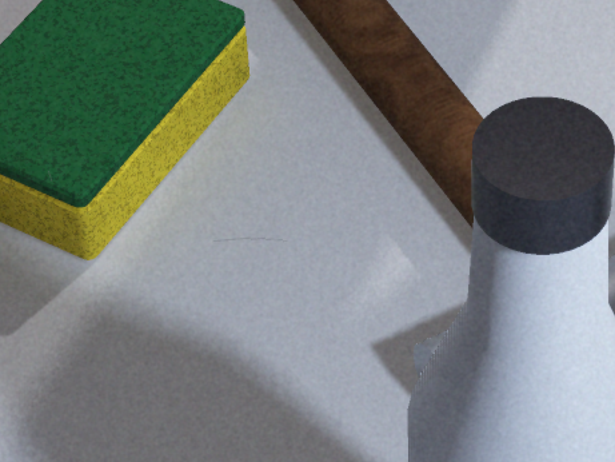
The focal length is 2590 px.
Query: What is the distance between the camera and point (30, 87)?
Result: 33.2 inches.
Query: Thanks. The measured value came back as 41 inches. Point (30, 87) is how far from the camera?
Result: 41 inches.
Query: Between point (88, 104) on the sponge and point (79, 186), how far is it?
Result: 1.7 inches.
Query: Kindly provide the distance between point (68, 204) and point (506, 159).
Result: 14.6 inches.
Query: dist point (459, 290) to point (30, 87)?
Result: 7.5 inches.
